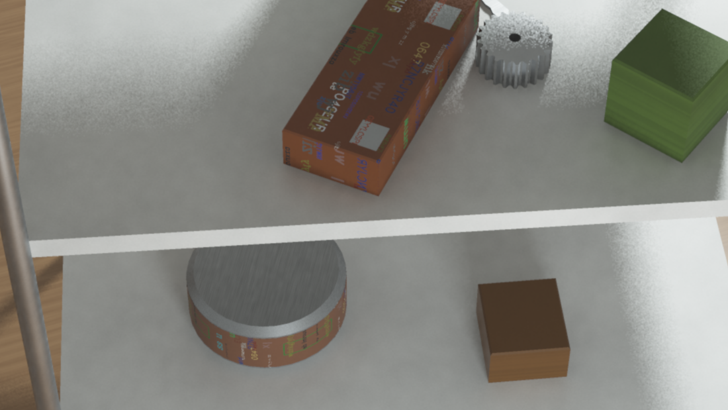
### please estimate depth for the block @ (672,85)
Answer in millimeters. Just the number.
917

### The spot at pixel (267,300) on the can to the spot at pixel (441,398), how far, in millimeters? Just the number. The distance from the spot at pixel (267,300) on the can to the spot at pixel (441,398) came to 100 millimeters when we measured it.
100

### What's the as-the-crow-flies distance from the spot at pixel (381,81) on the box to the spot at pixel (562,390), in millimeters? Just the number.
214

